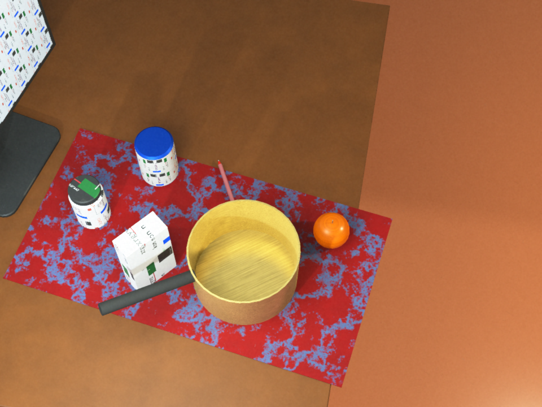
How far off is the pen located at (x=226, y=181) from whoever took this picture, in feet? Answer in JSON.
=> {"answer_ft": 5.7}
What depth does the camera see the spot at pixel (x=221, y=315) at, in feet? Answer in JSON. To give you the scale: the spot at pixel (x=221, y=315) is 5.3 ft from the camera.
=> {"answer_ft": 5.3}
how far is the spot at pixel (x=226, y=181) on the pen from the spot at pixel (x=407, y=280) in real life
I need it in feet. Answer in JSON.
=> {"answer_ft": 2.8}
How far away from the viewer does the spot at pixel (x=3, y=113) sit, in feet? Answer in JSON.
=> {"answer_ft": 5.7}
